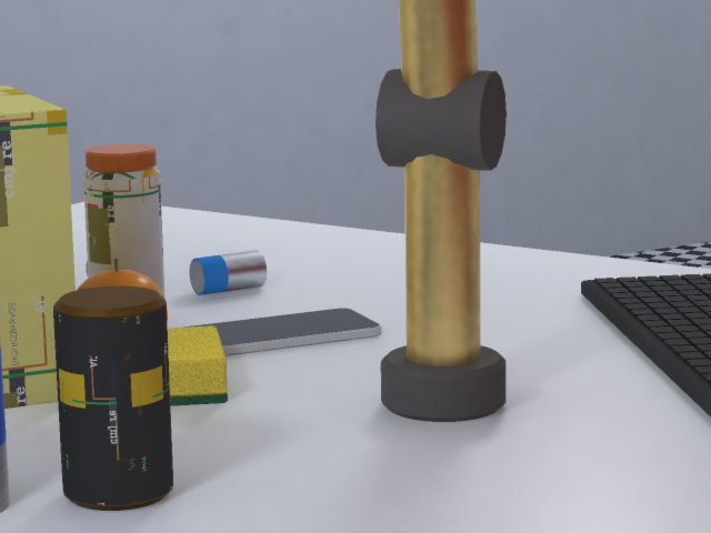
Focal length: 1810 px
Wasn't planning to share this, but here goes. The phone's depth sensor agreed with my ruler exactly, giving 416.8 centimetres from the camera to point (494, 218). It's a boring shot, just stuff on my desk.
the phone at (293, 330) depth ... 128 centimetres.
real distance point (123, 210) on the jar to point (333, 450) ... 31.3 centimetres.
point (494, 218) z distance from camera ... 416.8 centimetres.
